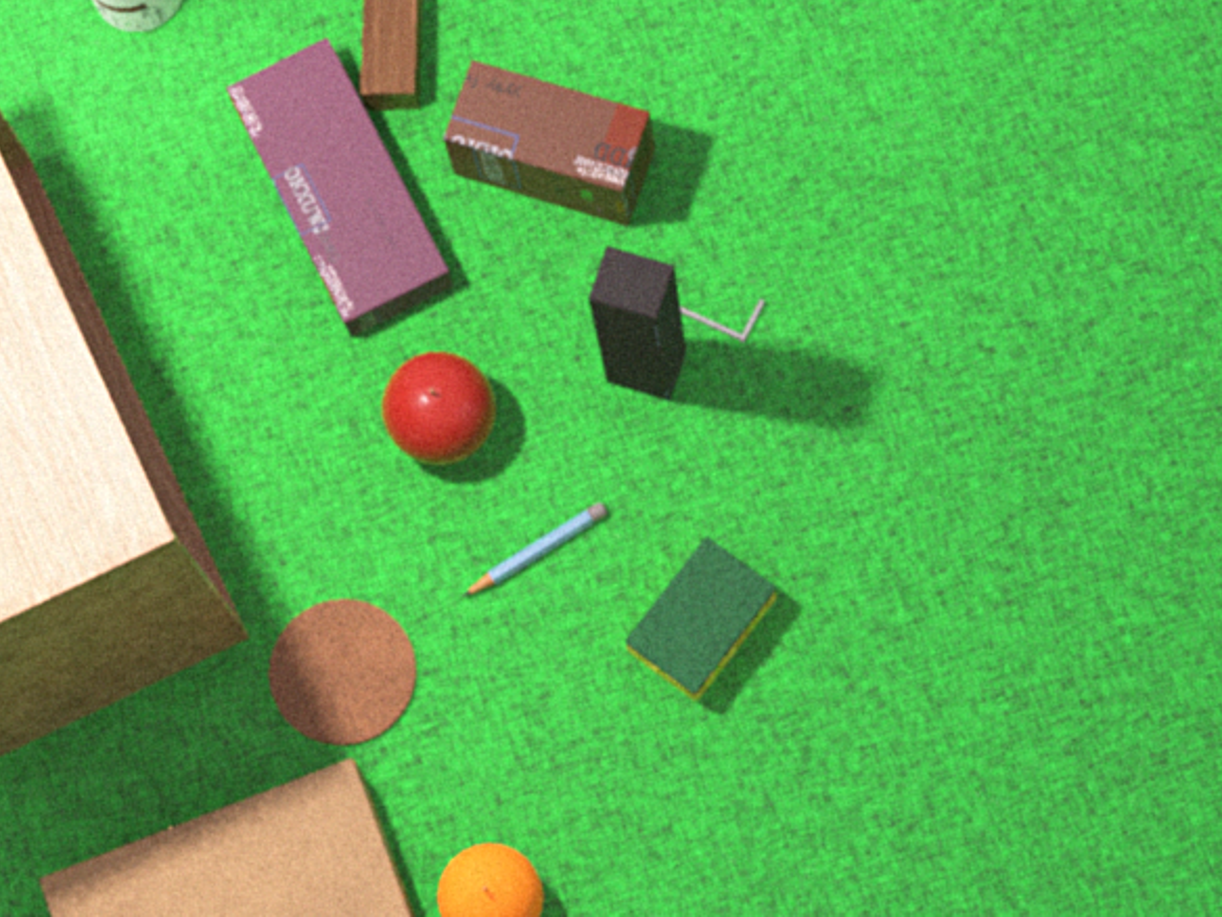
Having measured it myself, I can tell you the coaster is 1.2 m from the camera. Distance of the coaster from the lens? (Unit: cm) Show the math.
Depth = 120.0 cm (from the question)
Answer: 120.0 cm
